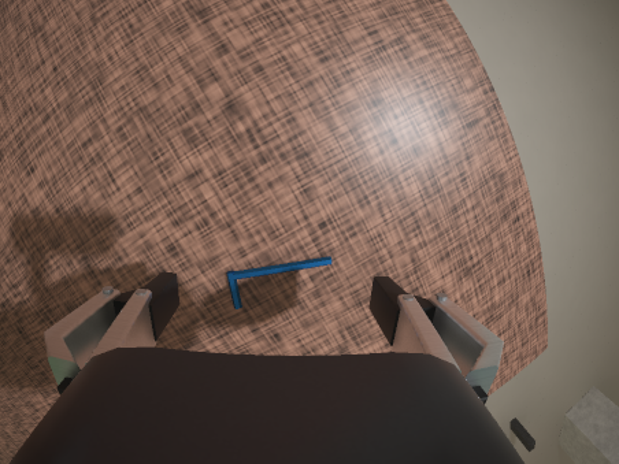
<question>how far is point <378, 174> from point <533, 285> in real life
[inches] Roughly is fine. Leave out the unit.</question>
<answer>8</answer>
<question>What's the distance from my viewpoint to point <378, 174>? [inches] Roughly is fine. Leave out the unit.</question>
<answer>8</answer>
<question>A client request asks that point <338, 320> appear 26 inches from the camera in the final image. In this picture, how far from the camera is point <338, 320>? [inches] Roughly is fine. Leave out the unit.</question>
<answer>8</answer>
